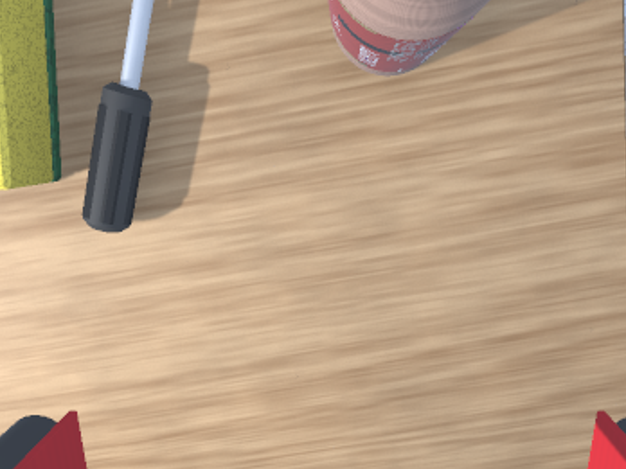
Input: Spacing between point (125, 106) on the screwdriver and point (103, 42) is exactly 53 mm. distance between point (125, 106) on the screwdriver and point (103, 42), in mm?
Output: The answer is 53 mm.
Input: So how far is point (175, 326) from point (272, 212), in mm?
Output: I get 110 mm.
